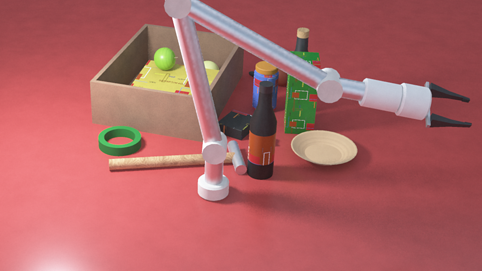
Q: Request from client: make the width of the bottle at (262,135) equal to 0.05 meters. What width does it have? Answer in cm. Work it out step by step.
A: Depth ~ 167.4 cm
Endpoints: (249, 129), (276, 131)
Size in pixels = sqrt((276 - 249)**2 + (131 - 129)**2) = 27 px
Focal length ~ 750 px
Physical size = depth * size in pixels / focal length = 167.4 * 27 / 750 = 6.0 cm
